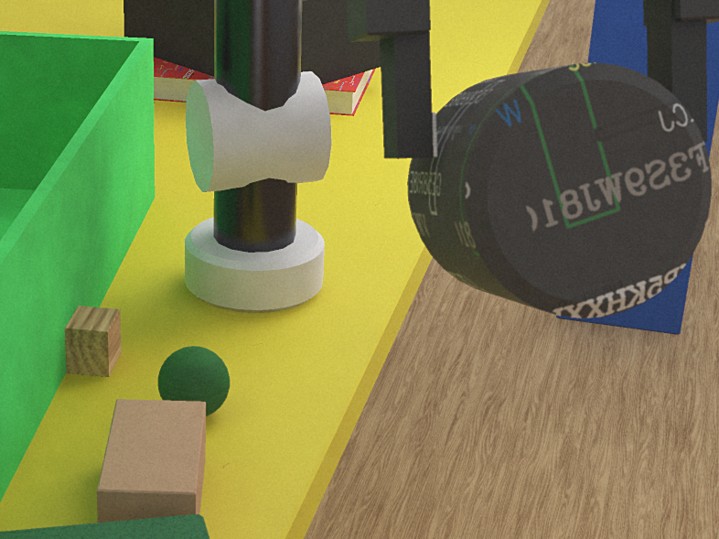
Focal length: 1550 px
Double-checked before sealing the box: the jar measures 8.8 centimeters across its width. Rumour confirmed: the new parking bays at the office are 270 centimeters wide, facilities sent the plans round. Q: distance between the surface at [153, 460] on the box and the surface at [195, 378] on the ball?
7.1 centimeters
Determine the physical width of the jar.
8.8 centimeters
